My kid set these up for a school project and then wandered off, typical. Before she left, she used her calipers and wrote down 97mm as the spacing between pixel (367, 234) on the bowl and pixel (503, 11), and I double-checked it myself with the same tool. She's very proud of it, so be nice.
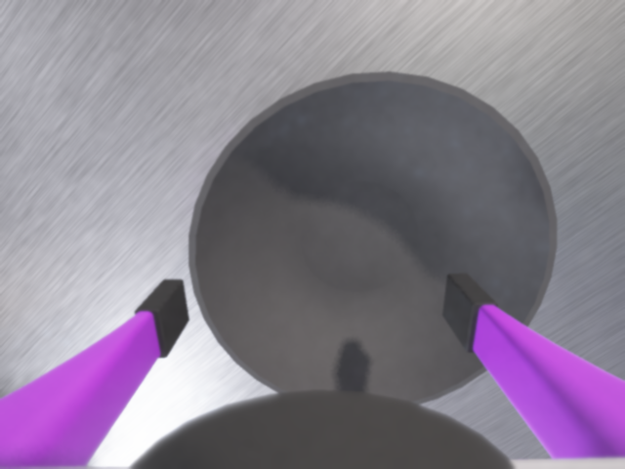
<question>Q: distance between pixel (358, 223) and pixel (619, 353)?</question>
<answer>About 151mm.</answer>
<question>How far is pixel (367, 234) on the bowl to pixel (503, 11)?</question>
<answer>97mm.</answer>
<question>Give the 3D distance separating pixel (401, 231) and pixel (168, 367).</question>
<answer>About 137mm.</answer>
